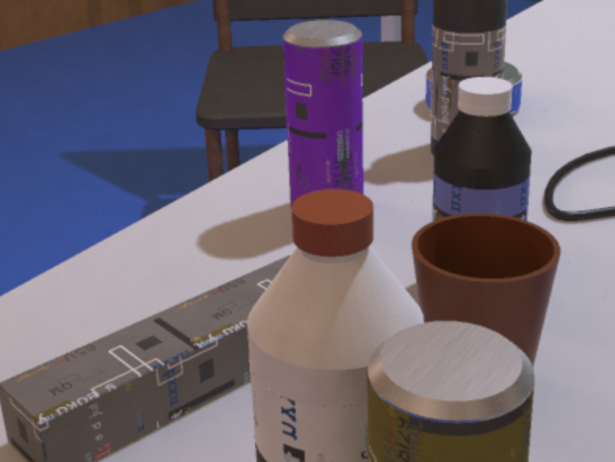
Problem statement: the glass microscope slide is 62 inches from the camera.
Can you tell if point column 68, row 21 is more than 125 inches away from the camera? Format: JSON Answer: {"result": true}
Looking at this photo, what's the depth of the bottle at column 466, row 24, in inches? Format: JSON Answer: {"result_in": 29}
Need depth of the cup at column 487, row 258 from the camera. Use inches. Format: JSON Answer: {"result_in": 21}
